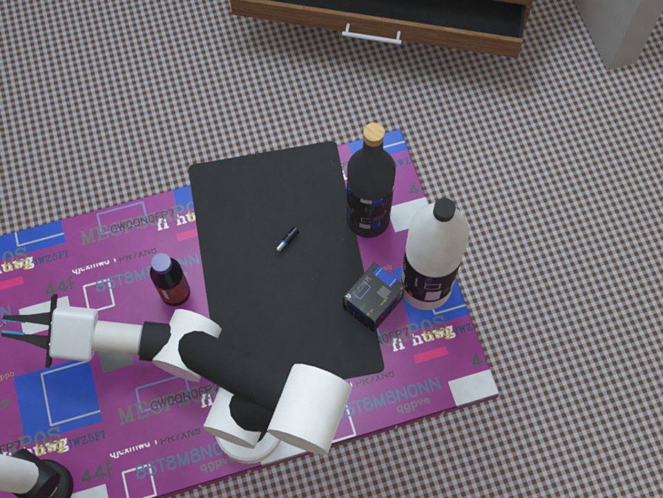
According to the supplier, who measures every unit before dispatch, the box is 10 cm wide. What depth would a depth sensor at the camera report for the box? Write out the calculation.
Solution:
Physical size ≈ 10.0 cm (as stated)
Opposite edges: (355, 317), (391, 276)
Apparent size = √((391 − 355)² + (317 − 276)²) = 55 px
Focal length ≈ 930 px
Depth = focal length × physical size ÷ apparent size = 930 × 10.0 ÷ 55 = 169.1 cm
